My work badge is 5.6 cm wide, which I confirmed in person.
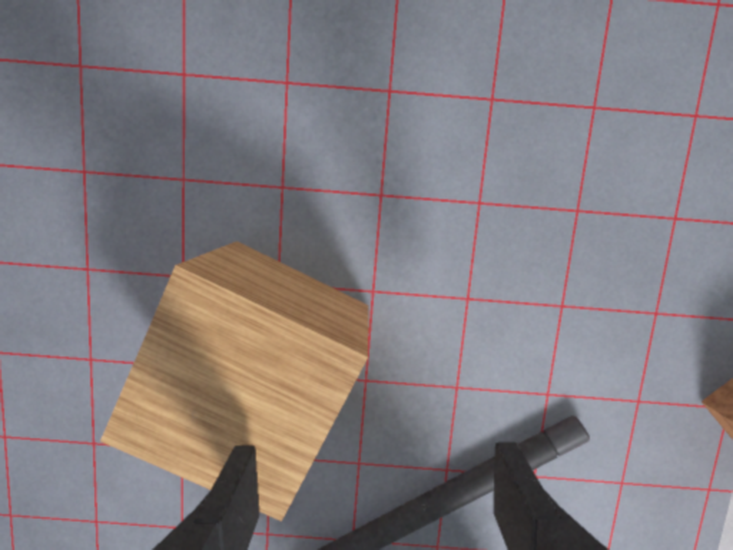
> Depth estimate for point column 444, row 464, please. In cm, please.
18.1 cm
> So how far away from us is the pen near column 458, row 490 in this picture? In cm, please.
17.3 cm
